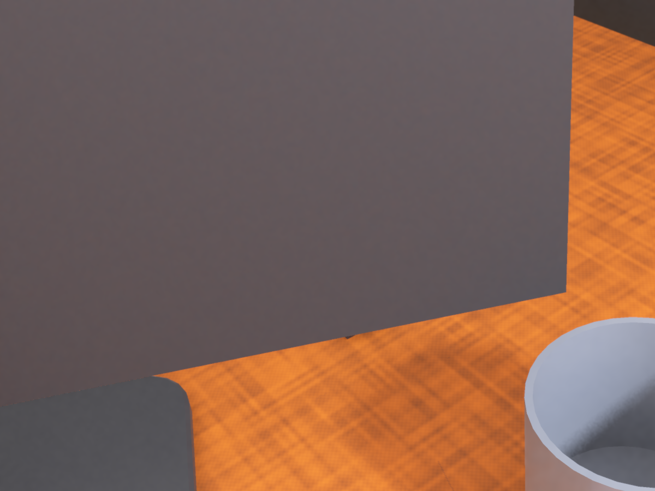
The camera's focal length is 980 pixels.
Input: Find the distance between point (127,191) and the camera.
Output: The distance between the lens and point (127,191) is 0.329 m.
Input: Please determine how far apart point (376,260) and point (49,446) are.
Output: In the real scene, point (376,260) and point (49,446) are separated by 0.204 m, point to point.
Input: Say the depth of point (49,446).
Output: The distance from the camera to point (49,446) is 0.468 m.
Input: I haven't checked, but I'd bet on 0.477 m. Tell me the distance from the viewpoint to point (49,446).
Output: The distance from the camera to point (49,446) is 0.468 m.
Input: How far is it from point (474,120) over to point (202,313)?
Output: In the real scene, point (474,120) and point (202,313) are separated by 0.122 m, point to point.
